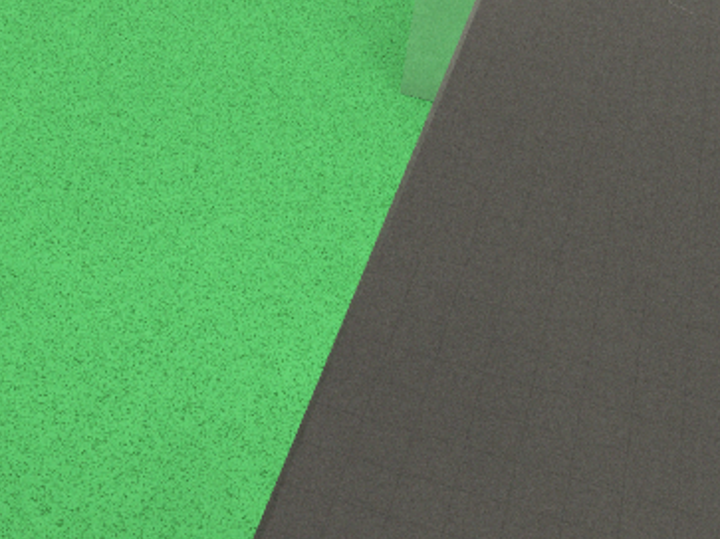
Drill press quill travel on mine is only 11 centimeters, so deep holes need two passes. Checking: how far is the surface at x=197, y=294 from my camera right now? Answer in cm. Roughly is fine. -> 143
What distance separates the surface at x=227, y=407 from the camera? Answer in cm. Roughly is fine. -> 130
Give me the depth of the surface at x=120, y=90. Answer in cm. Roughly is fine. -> 174
